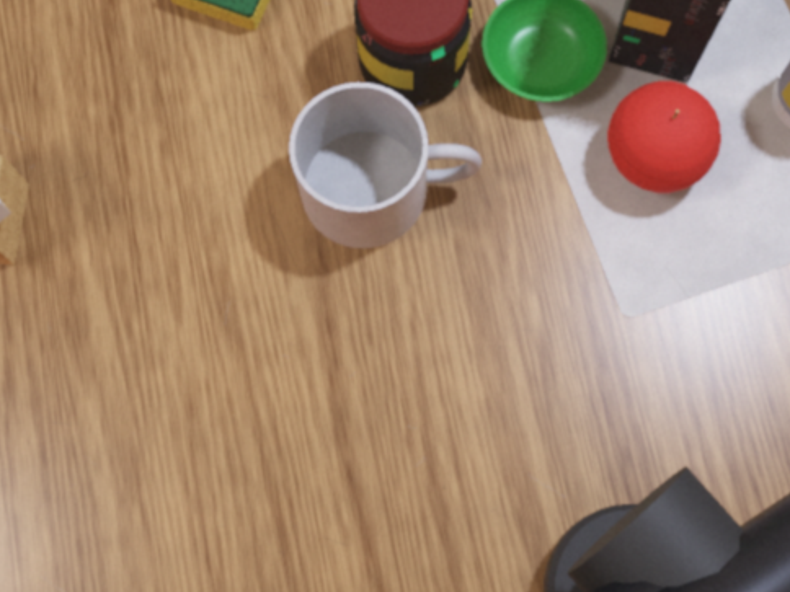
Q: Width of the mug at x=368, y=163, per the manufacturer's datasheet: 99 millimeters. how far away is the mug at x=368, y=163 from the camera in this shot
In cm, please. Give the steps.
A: Actual size ≈ 9.9 cm (as stated)
Edges: (306, 211), (419, 114)
Size in pixels = √((419 − 306)² + (211 − 114)²) = 149 px
Focal length ≈ 1210 px
Depth = focal length × actual size ÷ size in pixels = 1210 × 9.9 ÷ 149 = 80.4 cm
